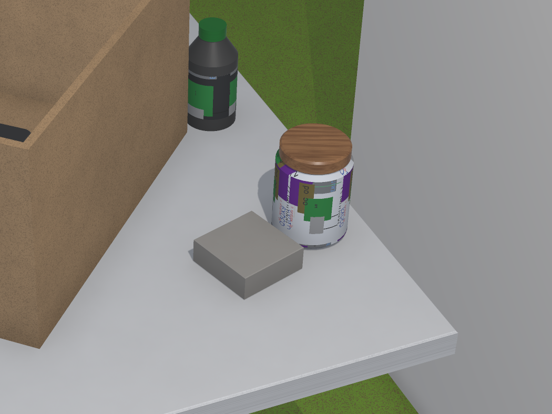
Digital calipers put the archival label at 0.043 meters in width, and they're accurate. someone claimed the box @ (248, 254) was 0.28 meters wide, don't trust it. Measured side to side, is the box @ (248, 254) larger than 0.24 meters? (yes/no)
no
